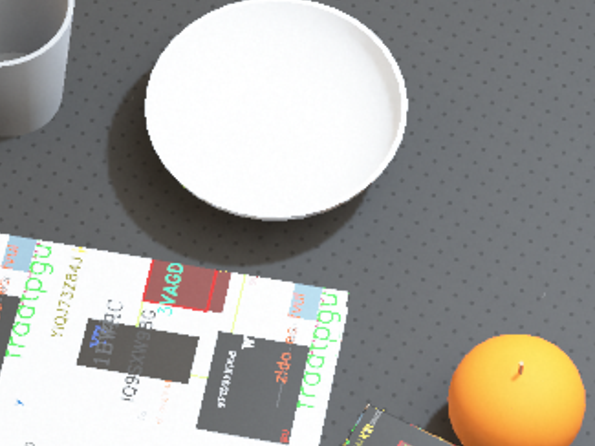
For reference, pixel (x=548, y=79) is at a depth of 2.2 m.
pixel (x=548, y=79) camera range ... 2.2 m
